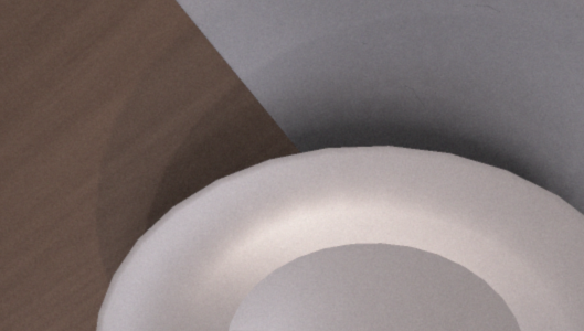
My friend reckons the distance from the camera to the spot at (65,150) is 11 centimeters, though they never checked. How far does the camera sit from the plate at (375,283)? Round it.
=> approximately 23 centimeters
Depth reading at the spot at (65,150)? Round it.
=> approximately 23 centimeters
